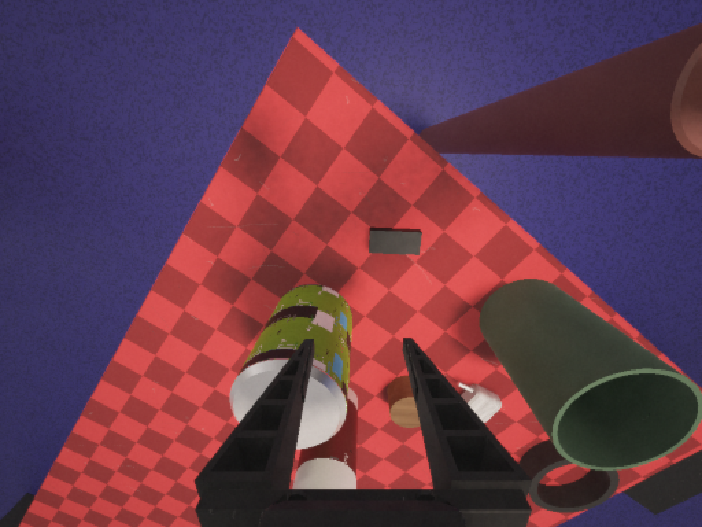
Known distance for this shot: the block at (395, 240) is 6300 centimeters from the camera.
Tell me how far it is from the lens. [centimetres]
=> It looks closer to 23.7 centimeters, so I'd double-check that 6300 centimeters.
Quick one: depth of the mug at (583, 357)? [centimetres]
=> Estimated at 16.7 centimeters.
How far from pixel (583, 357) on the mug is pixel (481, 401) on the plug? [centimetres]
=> Roughly 14.5 centimeters.
